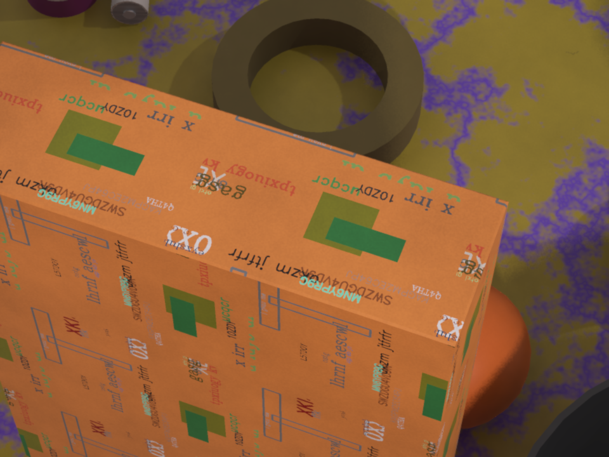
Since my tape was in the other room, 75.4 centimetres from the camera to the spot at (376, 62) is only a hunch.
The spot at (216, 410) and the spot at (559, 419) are 14.8 centimetres apart.
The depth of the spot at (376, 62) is 91.5 centimetres.
